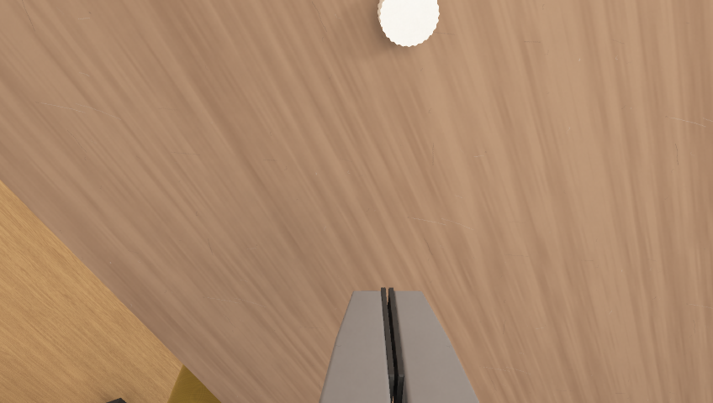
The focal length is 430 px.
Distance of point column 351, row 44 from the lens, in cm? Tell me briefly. Point column 351, row 44 sits 24.9 centimeters from the camera.
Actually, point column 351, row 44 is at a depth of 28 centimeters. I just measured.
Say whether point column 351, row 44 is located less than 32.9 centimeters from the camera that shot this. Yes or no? yes
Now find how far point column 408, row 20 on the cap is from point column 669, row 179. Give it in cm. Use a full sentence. A straight line from point column 408, row 20 on the cap to point column 669, row 179 would be 24.4 centimeters long.
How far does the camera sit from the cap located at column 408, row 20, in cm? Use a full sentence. The z-distance from the camera to the cap located at column 408, row 20 is 24.8 centimeters.
